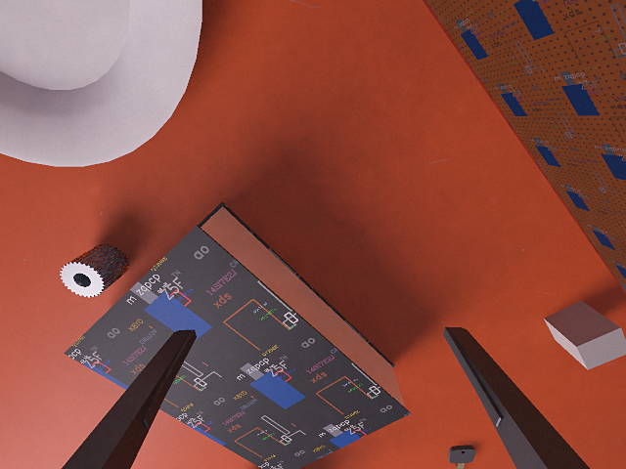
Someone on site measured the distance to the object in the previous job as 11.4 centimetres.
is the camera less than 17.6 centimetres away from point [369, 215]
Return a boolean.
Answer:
true
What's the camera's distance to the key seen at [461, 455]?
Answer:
around 24.1 centimetres
